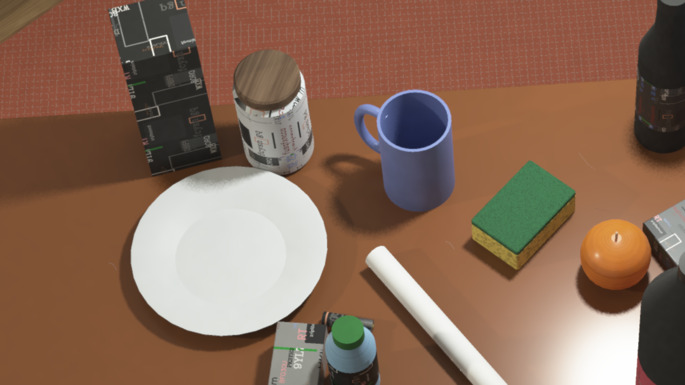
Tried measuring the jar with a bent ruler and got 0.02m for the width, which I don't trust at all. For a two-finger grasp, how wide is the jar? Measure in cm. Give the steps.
Distance ≈ 229.2 cm
Opposite edges: (238, 117), (308, 106)
Size in the image = √((308 − 238)² + (117 − 106)²) = 71 px
Focal length ≈ 2320 px
True size = distance × size in the image / focal length = 229.2 × 71 / 2320 = 7.0 cm
